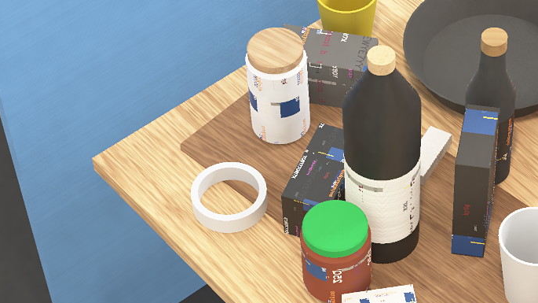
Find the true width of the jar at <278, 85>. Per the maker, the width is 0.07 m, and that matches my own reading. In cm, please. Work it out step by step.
Physical span = 7.0 cm (as stated)
So the width is 7.0 cm.
